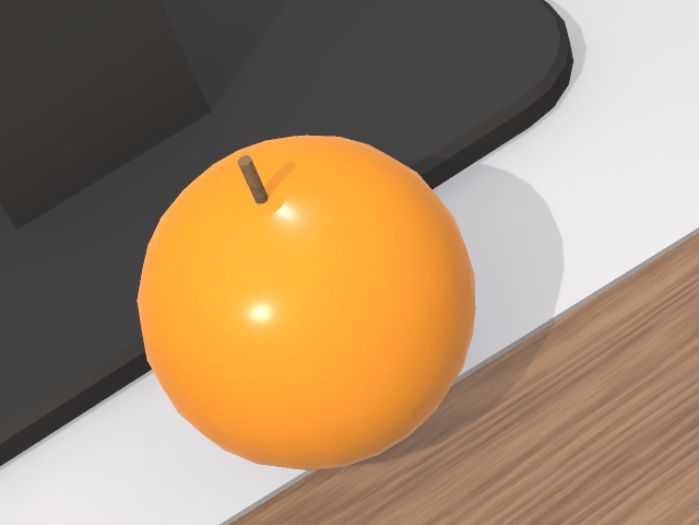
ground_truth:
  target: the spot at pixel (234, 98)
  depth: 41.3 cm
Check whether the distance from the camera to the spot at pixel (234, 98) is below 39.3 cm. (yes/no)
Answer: no
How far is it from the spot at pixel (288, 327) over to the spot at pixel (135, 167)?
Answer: 13.1 cm
